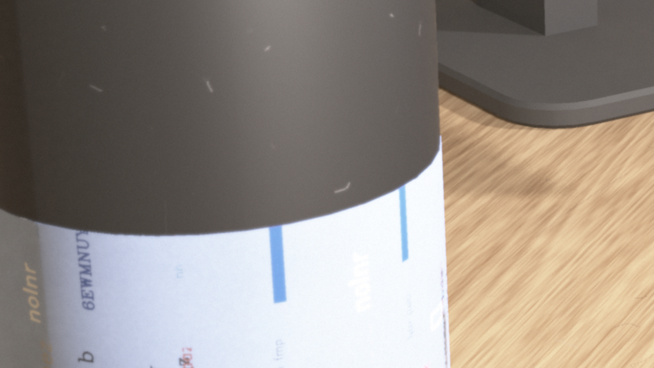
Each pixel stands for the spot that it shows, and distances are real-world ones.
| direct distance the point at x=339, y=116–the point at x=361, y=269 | 2.9 centimetres |
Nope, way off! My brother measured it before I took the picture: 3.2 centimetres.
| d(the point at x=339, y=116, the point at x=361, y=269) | 3.2 centimetres |
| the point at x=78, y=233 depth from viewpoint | 48 centimetres |
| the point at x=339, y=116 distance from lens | 47.6 centimetres |
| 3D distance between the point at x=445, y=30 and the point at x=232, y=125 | 68 centimetres |
